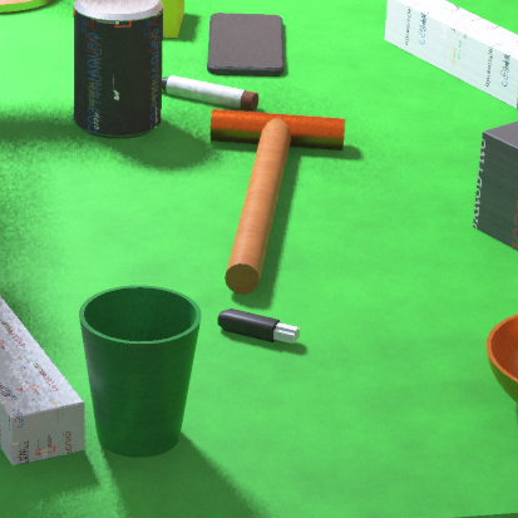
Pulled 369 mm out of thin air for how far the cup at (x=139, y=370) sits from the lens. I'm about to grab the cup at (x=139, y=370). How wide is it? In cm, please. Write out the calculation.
Distance from the camera ≈ 120.0 cm
Edge pixels: (87, 362), (190, 379)
Size in the image = √((190 - 87)² + (379 - 362)²) = 104 px
Focal length ≈ 1970 px
Actual size = distance from the camera × size in the image / focal length = 120.0 × 104 / 1970 = 6.3 cm
